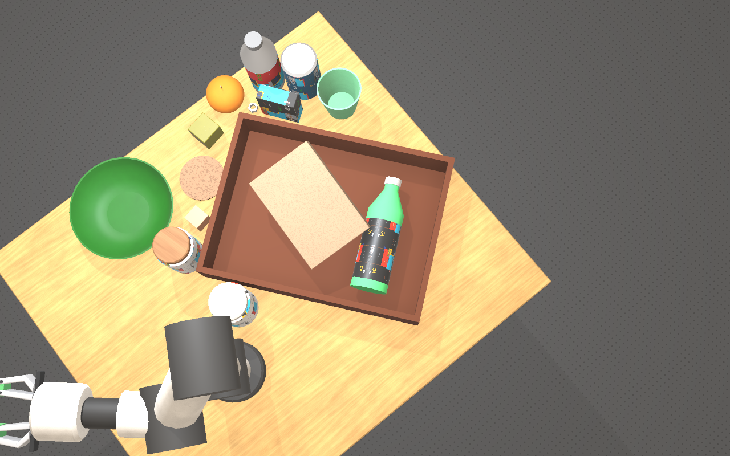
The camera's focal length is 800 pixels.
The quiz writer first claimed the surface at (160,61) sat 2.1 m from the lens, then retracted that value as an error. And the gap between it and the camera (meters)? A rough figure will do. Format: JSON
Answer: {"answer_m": 2.3}
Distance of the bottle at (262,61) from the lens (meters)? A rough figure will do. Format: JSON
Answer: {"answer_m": 1.4}
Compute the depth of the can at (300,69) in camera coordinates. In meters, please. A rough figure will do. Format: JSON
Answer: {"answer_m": 1.4}
